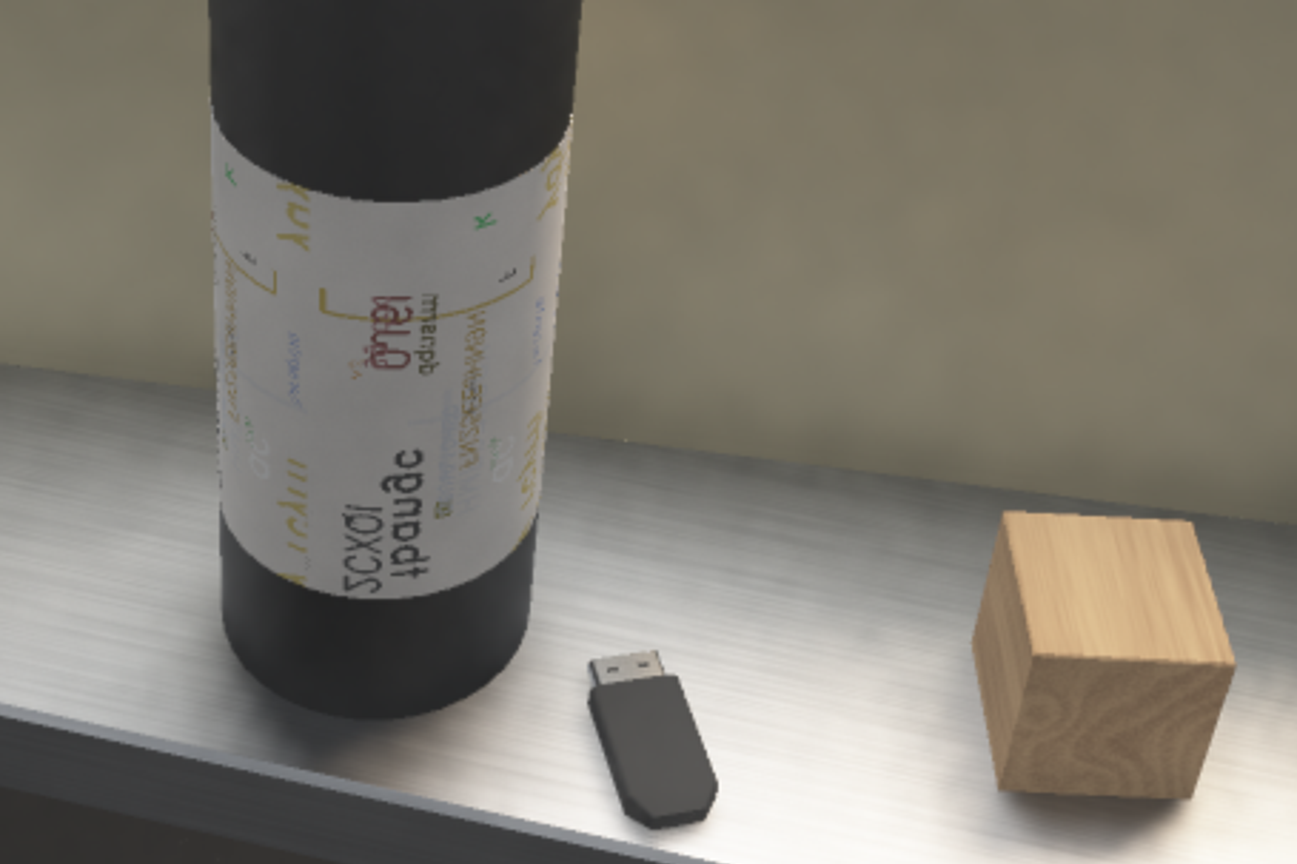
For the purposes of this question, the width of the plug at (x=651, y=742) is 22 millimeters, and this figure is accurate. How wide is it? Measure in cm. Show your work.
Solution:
Real size ≈ 2.2 cm (given)
There's nothing to calculate: the width is 2.2 cm.
